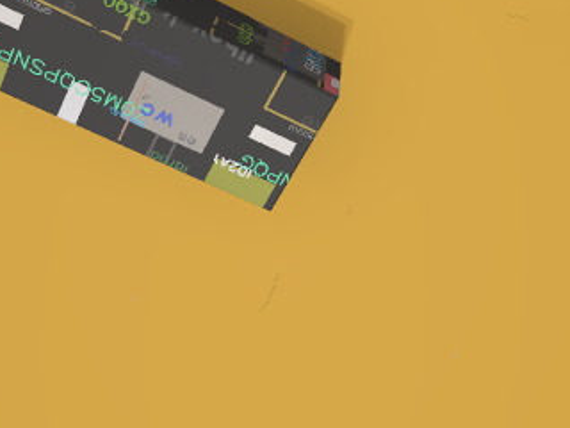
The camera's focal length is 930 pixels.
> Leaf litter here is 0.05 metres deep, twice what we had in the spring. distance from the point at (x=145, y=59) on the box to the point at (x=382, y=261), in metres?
roughly 0.12 metres
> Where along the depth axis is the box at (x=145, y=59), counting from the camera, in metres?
roughly 0.28 metres
